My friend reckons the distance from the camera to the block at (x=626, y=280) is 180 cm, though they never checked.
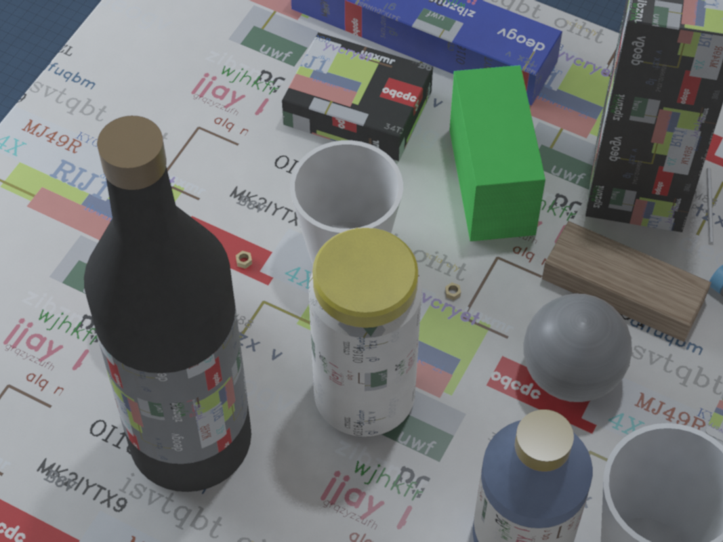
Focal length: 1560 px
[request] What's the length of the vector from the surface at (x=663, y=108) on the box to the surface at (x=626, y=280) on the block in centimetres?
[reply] 12
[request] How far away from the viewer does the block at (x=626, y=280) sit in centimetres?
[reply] 100.2
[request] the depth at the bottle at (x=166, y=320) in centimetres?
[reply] 78.4
